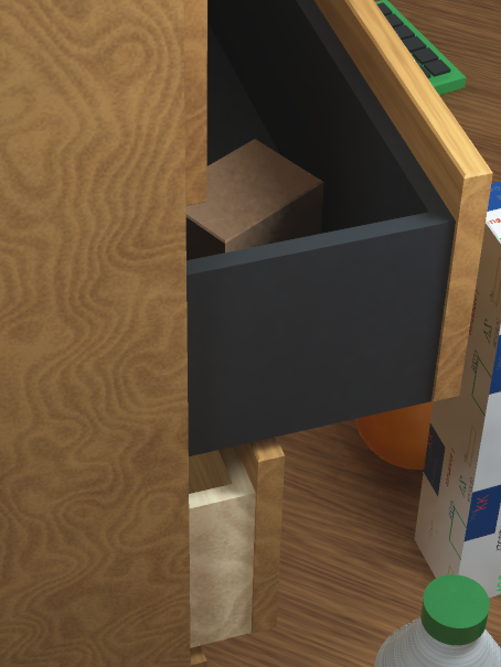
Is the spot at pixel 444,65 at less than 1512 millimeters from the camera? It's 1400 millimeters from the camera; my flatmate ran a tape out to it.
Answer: yes
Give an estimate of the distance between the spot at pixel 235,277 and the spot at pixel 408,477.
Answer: Between the spot at pixel 235,277 and the spot at pixel 408,477, the distance is 469 millimeters.
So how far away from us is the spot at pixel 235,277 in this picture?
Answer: The z-distance from the camera to the spot at pixel 235,277 is 647 millimeters.
